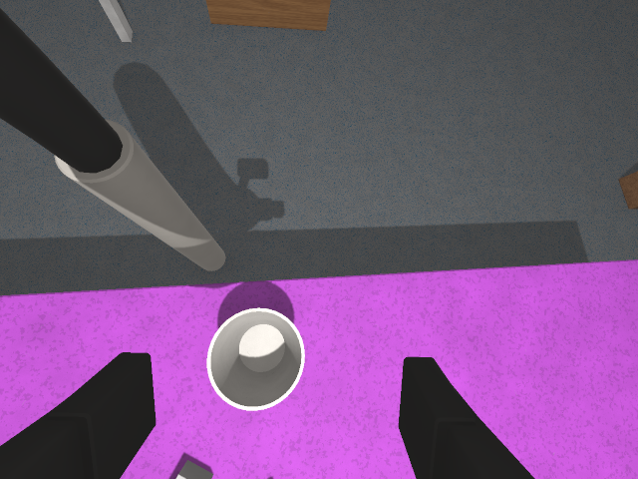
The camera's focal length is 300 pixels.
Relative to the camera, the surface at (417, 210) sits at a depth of 1.194 metres.
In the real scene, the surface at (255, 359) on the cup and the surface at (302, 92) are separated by 1.19 metres, point to point.
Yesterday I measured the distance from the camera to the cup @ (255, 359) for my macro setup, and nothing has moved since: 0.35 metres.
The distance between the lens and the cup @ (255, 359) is 0.35 metres.
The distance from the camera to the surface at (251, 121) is 1.202 metres.
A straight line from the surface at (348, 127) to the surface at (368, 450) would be 1.157 metres long.
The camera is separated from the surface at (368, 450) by 0.345 metres.
